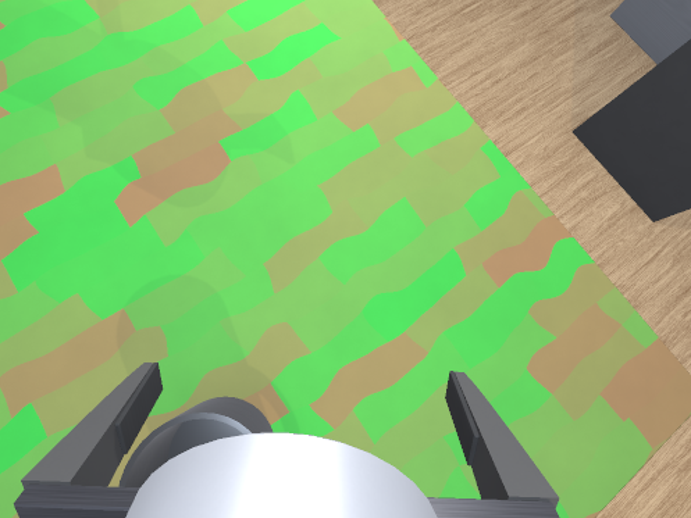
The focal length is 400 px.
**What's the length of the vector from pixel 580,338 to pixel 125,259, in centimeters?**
35.9cm

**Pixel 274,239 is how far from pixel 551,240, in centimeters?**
23.3cm

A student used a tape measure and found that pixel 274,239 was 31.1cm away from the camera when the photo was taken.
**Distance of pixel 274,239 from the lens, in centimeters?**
31.1cm

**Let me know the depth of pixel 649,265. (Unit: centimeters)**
136.1cm

